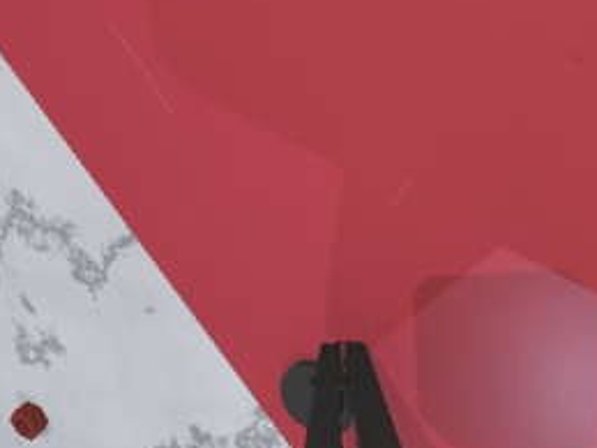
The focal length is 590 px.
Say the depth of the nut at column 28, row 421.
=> about 0.244 meters
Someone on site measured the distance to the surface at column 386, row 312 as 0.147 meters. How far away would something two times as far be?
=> 0.294 meters
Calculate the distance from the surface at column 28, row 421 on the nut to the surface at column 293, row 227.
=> about 0.148 meters
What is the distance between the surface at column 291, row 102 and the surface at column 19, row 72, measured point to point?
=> about 0.085 meters
